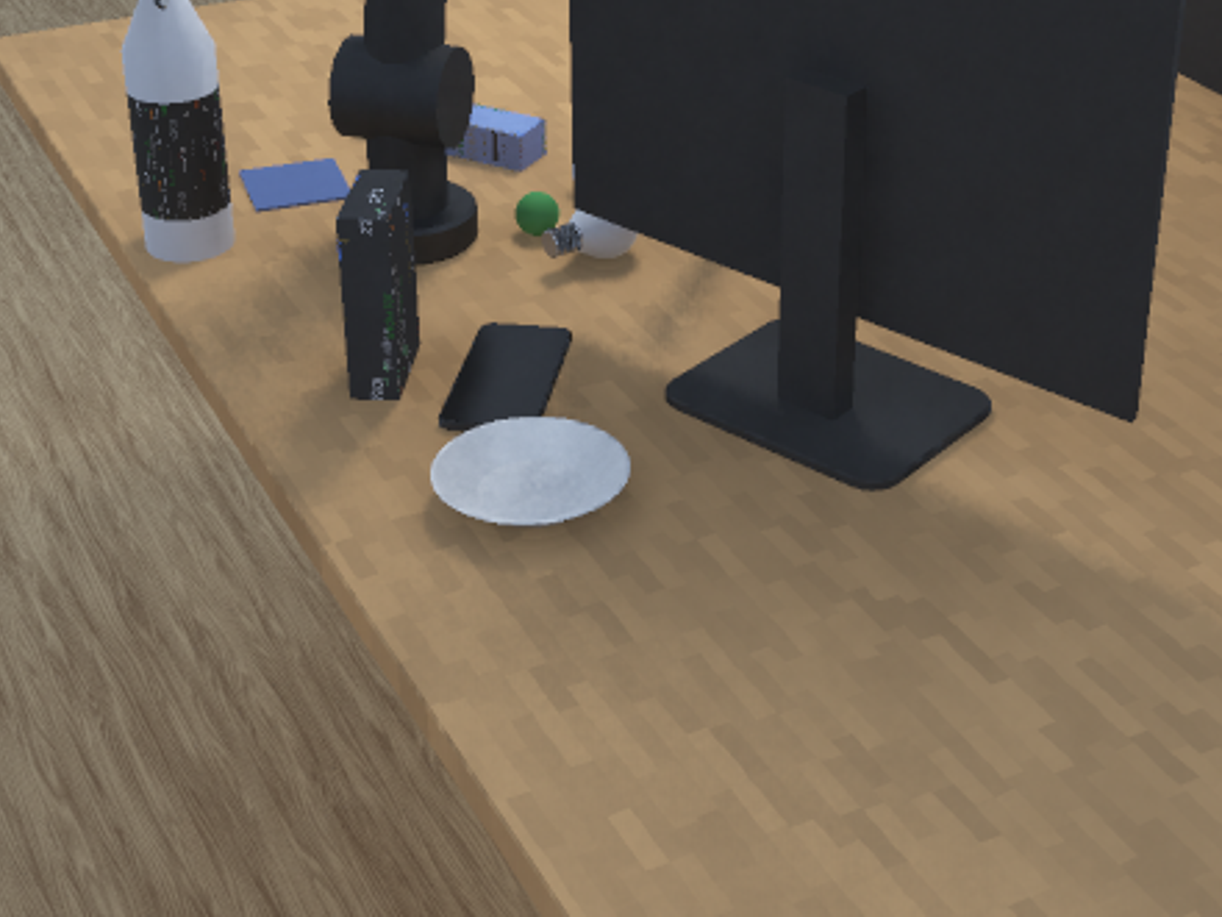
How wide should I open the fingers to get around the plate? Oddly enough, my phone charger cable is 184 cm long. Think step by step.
Depth ~ 153.1 cm
Endpoints: (431, 472), (629, 472)
Size in pixels = 629 - 431 = 198 px
Focal length ~ 2110 px
Physical size = depth * size in pixels / focal length = 153.1 * 198 / 2110 = 14.4 cm
